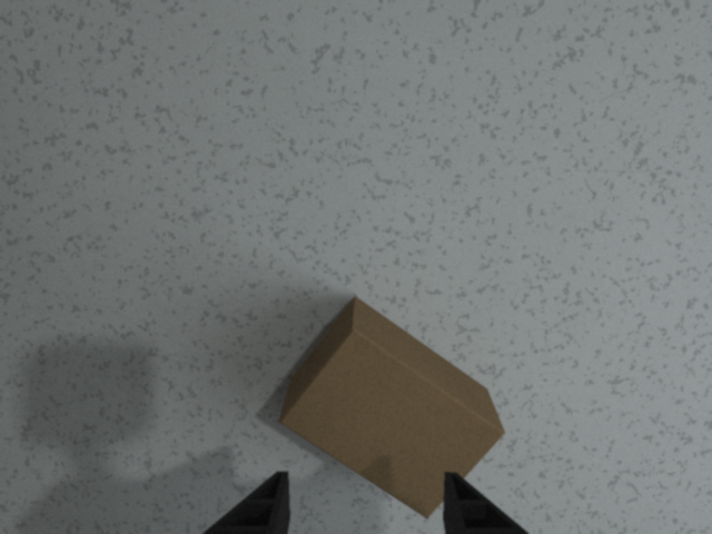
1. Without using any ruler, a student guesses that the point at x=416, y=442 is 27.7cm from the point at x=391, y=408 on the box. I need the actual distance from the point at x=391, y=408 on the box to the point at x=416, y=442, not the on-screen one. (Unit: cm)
1.6cm
